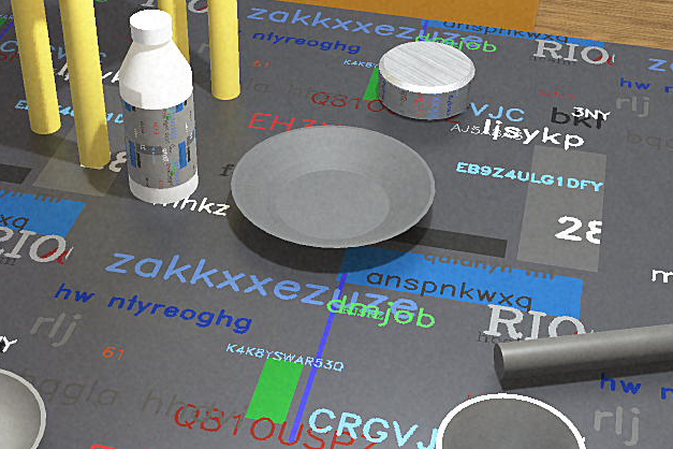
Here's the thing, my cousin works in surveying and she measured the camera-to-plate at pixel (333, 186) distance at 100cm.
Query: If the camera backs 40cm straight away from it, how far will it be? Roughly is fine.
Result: 140cm.
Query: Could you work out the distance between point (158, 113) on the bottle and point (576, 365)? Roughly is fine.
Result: 36cm.
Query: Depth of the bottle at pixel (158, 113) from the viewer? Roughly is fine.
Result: 93cm.
